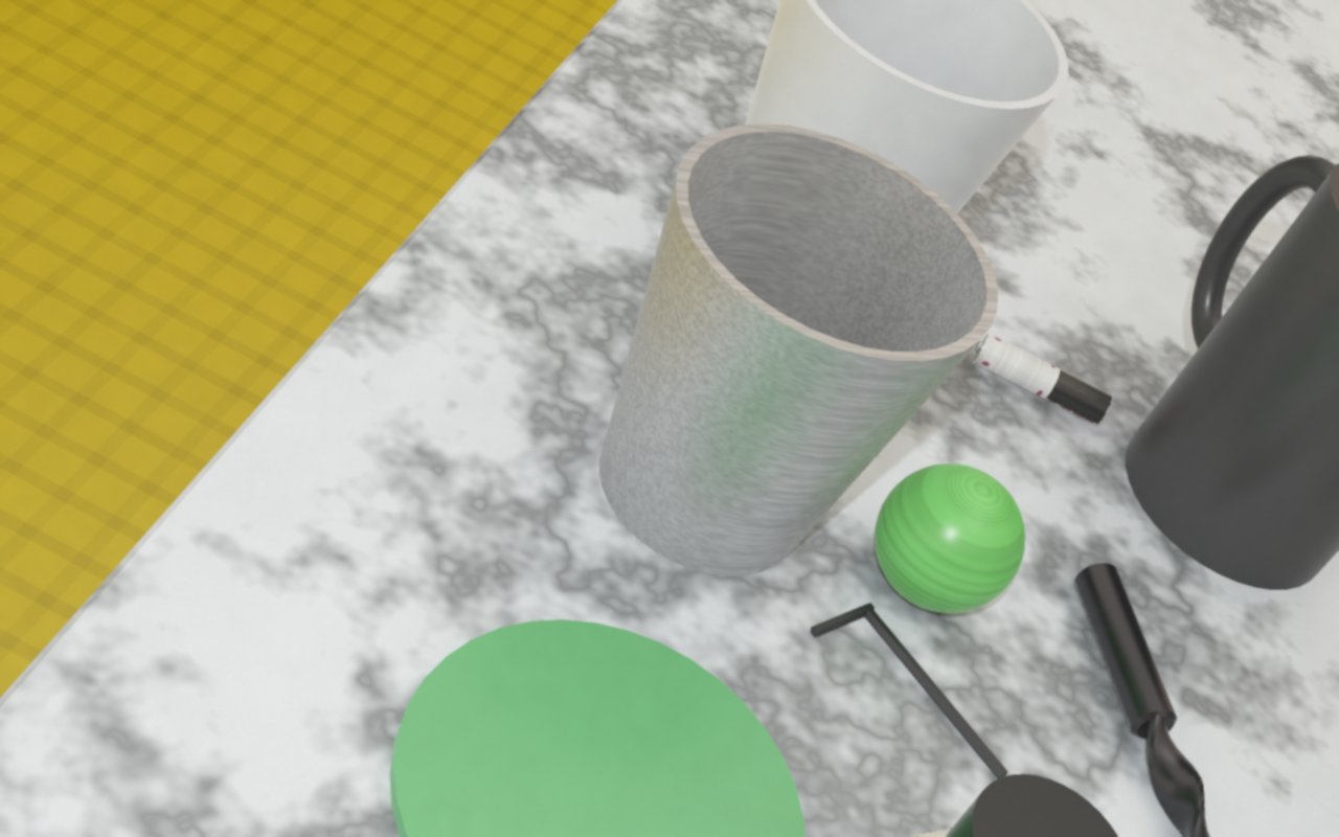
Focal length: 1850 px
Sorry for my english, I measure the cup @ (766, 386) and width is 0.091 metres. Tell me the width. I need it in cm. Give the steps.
Actual span = 9.1 cm (given)
There's nothing to calculate: the width is 9.1 cm.
